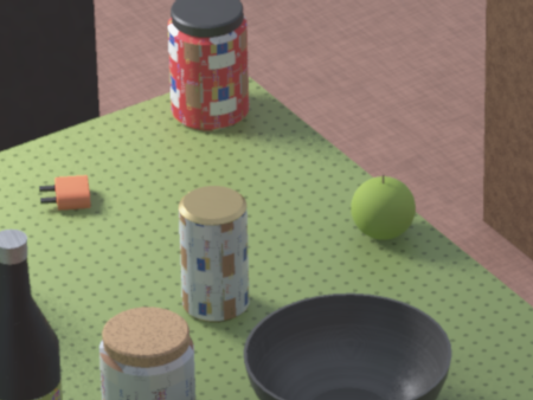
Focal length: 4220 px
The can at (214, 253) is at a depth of 4.07 m.
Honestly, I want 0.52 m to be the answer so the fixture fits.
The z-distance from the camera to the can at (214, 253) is 4.07 m.
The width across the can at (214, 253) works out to 0.07 m.
